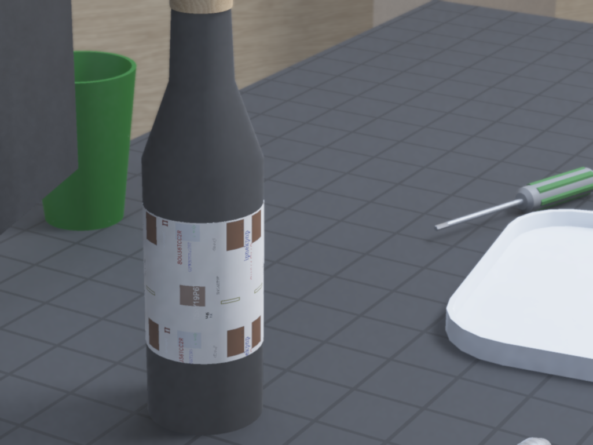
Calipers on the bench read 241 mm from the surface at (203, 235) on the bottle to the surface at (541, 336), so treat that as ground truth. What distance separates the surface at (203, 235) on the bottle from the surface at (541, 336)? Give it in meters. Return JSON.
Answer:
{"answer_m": 0.241}
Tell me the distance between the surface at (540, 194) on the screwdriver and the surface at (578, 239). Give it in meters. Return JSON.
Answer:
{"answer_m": 0.056}
